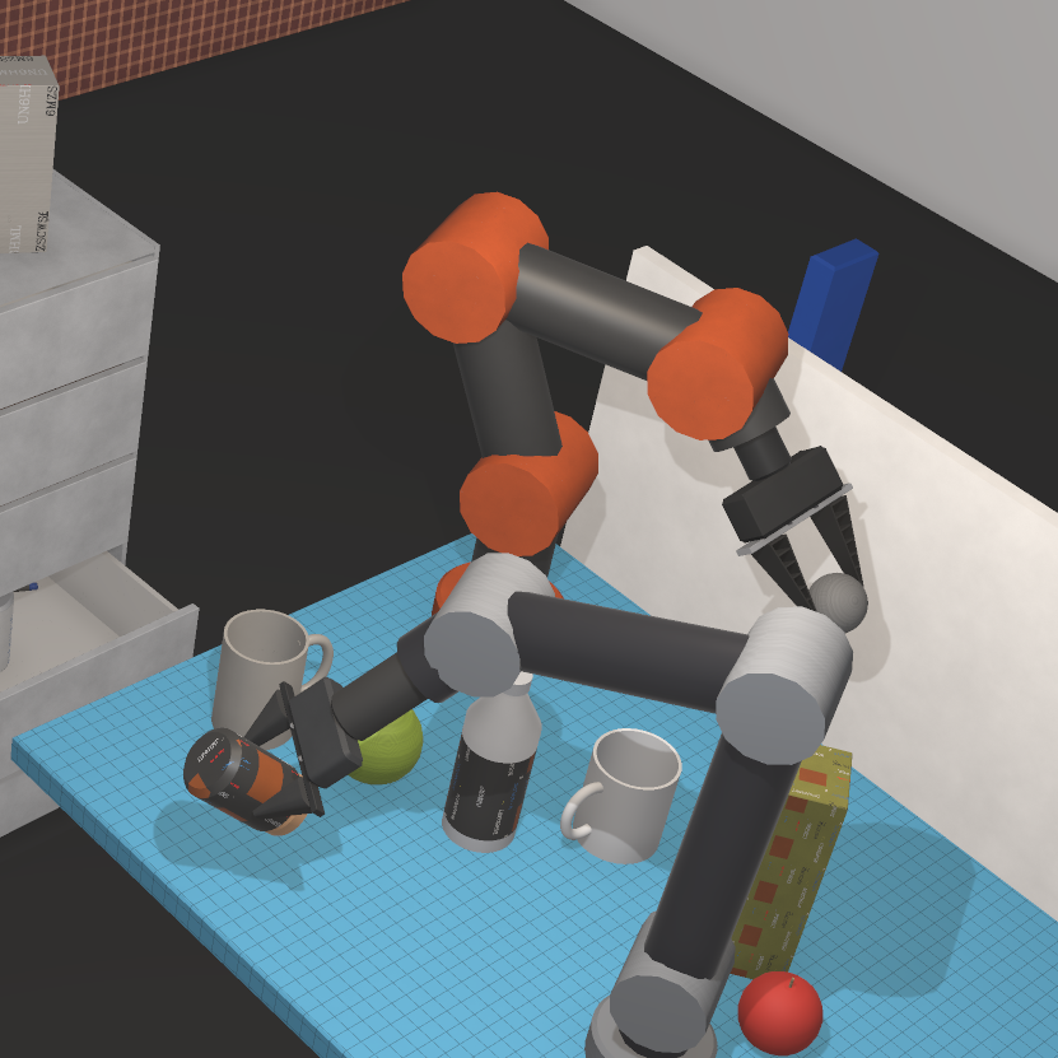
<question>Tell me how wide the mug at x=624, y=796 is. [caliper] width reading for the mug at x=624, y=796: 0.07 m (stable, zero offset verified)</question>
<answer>0.07 m</answer>
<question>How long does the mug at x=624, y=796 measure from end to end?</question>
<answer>0.1 m</answer>
